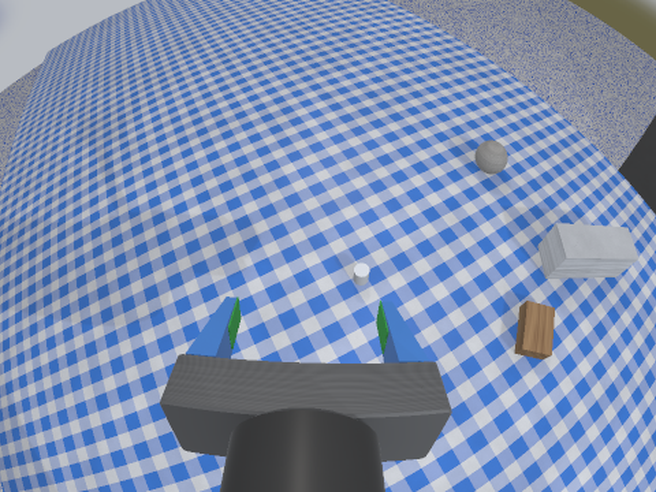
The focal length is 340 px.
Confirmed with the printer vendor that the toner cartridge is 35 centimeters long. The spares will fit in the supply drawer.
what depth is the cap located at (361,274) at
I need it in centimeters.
30.1 centimeters.
